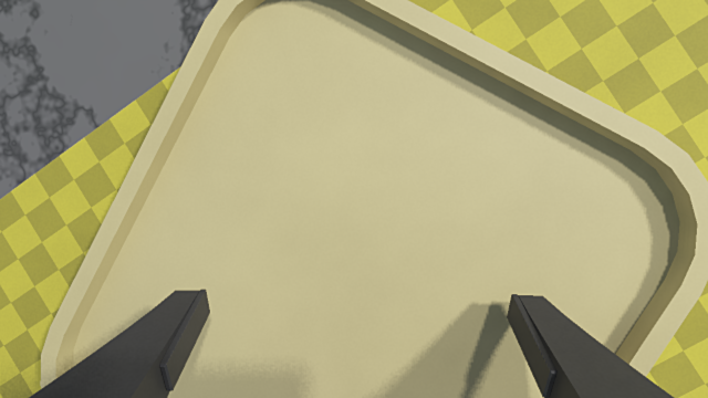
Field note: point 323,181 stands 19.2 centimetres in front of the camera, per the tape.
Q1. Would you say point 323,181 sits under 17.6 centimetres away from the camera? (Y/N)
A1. N

